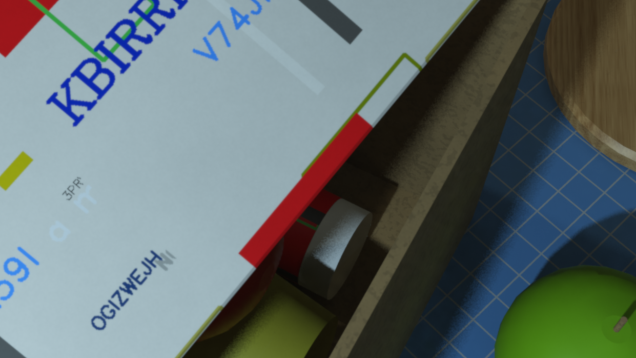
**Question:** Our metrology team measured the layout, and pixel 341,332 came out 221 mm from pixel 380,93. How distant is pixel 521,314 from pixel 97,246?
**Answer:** 215 mm

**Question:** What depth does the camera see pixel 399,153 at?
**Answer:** 455 mm

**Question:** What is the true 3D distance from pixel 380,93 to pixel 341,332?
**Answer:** 221 mm

